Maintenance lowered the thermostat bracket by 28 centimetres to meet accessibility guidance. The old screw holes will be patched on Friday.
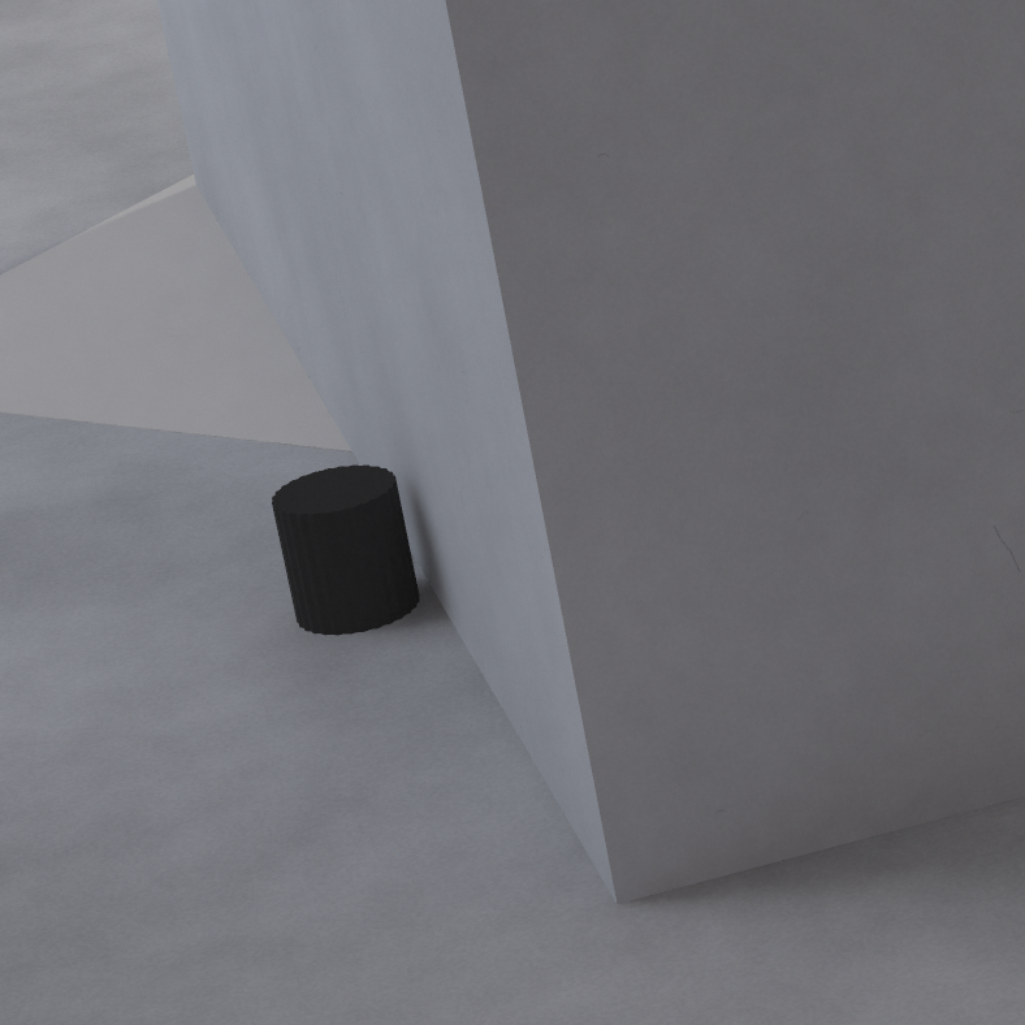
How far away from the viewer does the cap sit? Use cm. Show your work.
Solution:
True span ~ 2.1 cm
Endpoints: (285, 562), (407, 537)
Span in pixels = sqrt((407 - 285)**2 + (562 - 537)**2) = 125 px
Focal length ~ 5010 px
Depth = focal length * true span / span in pixels = 5010 * 2.1 / 125 = 84.2 cm
